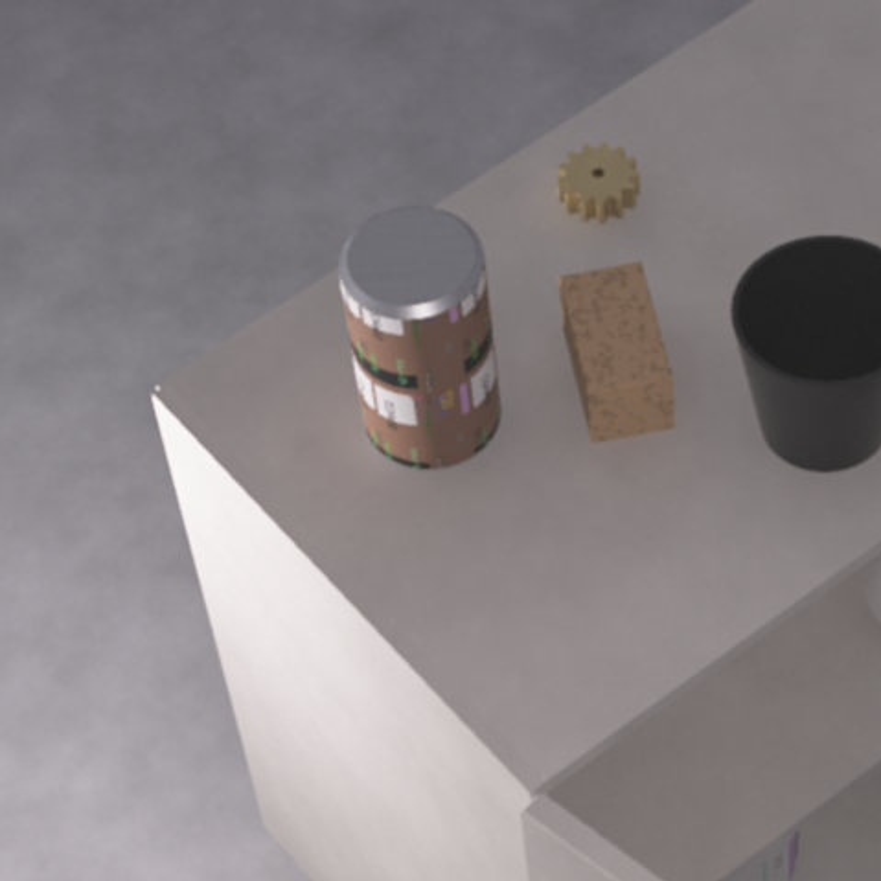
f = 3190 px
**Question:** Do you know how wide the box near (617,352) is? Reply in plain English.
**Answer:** The physical width of the box near (617,352) comes out to 0.04 meters.

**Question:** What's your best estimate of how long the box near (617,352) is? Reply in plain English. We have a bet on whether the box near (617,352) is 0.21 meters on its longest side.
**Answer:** The span of the box near (617,352) along its longest direction is 0.08 meters.

